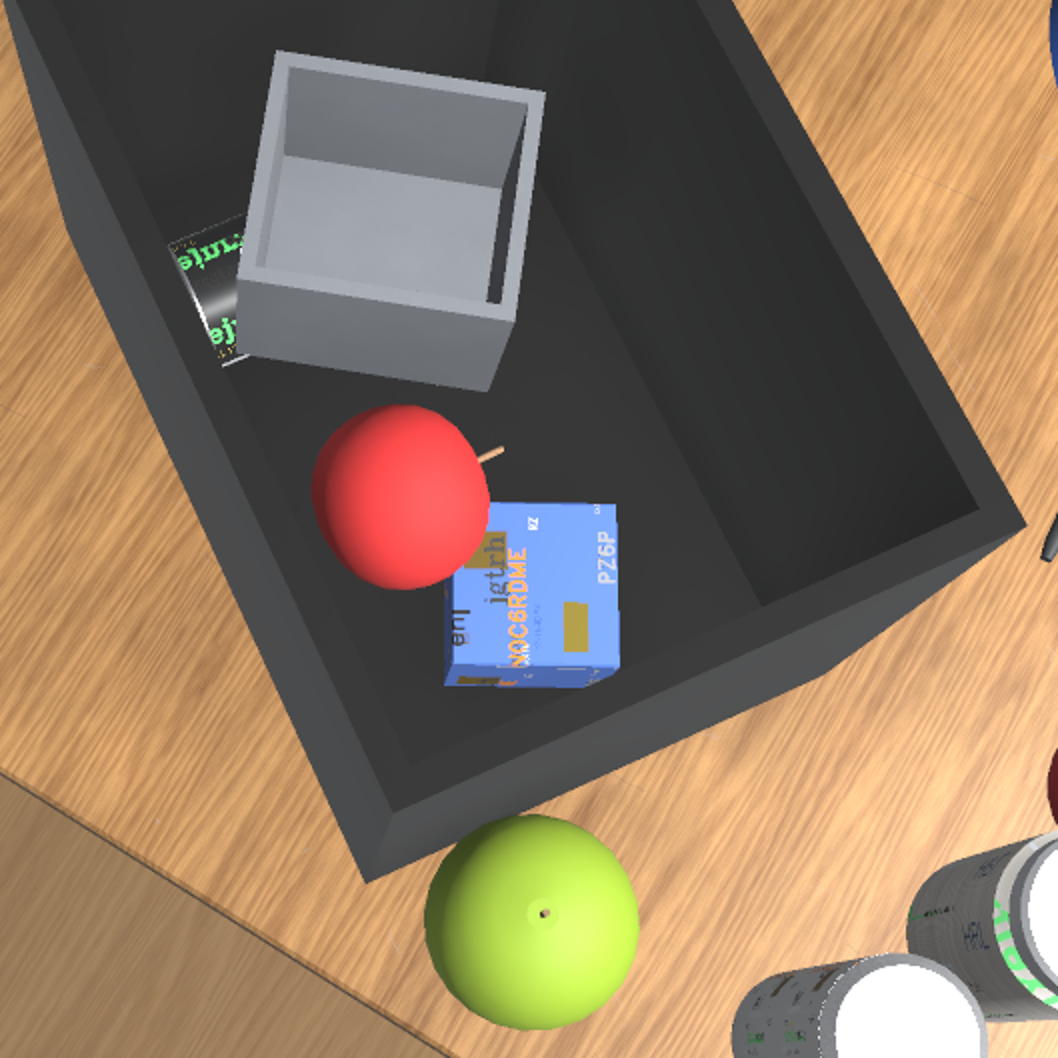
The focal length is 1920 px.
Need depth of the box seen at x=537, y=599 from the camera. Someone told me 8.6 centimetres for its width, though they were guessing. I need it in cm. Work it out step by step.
Actual size ~ 6.5 cm
Edge pixels: (445, 595), (617, 595)
Size in pixels = 617 - 445 = 172 px
Distance from the camera = focal length * actual size / size in pixels = 1920 * 6.5 / 172 = 72.6 cm
